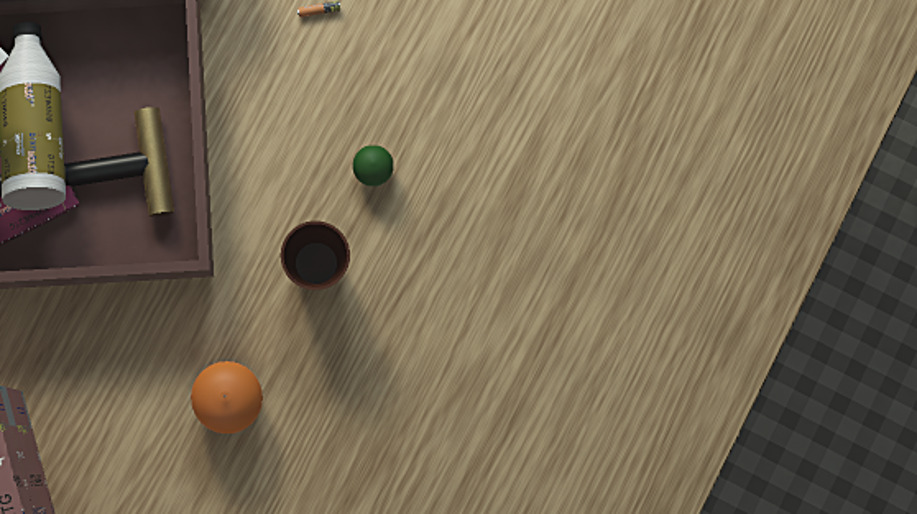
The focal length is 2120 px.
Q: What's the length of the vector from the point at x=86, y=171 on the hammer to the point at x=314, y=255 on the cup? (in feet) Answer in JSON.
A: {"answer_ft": 0.8}
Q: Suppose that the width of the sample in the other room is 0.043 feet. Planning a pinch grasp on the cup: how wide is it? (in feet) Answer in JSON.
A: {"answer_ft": 0.2}
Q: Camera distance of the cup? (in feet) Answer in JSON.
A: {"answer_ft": 7.2}
